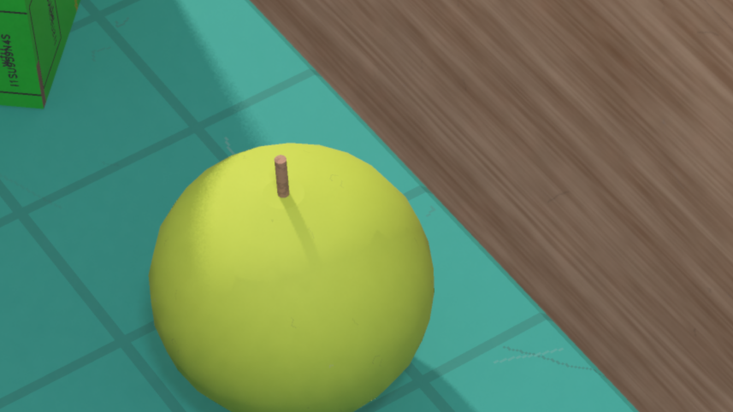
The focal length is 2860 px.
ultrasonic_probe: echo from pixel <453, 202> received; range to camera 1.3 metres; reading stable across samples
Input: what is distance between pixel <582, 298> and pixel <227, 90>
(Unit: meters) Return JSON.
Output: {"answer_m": 0.555}
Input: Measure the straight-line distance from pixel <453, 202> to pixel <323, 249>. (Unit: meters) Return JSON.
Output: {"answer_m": 0.722}
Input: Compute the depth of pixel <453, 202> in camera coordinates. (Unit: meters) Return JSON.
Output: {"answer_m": 1.3}
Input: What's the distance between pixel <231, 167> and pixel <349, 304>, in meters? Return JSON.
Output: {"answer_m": 0.041}
